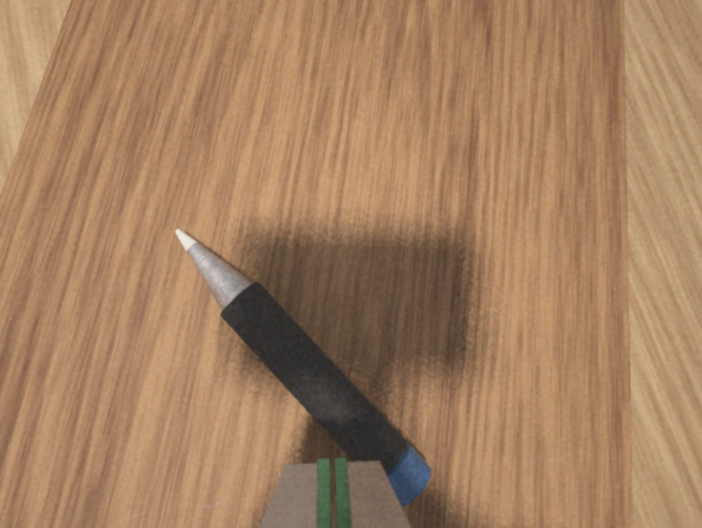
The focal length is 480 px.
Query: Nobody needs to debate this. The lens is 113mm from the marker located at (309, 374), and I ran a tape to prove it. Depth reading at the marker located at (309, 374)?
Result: 113mm
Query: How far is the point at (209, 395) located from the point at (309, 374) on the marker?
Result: about 28mm
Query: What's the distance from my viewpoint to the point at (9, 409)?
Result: about 112mm
